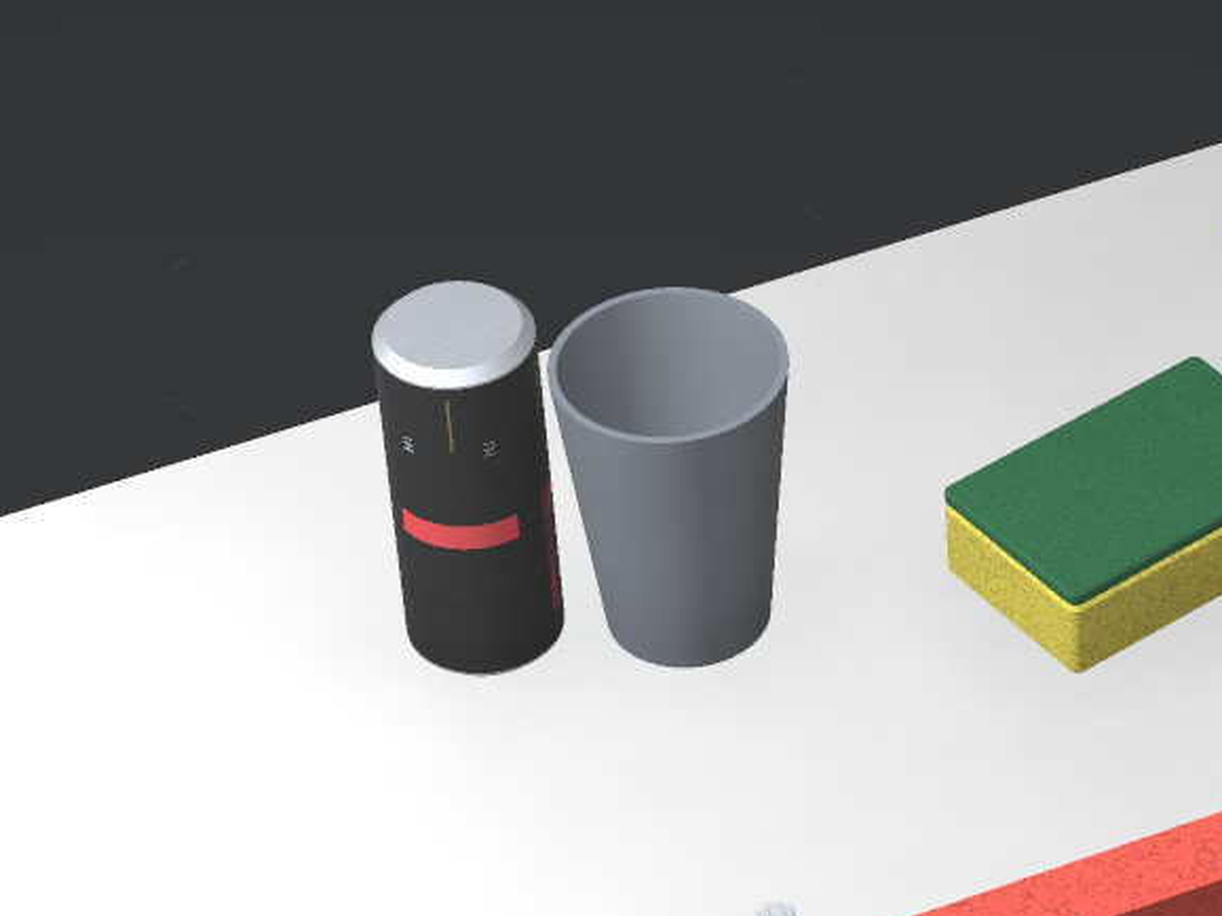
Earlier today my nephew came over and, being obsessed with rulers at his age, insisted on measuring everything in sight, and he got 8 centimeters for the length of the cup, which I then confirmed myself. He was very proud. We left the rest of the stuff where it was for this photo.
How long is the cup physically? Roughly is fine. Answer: 8 centimeters
